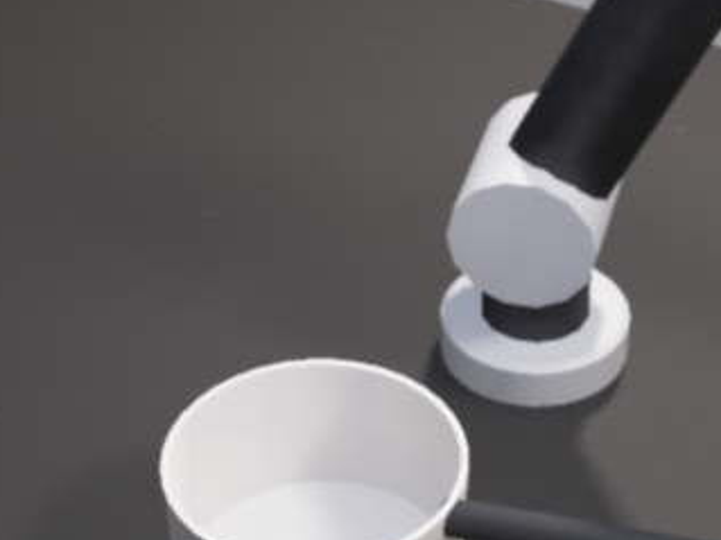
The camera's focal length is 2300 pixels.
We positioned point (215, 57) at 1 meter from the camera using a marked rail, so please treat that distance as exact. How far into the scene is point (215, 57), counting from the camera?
1 meter

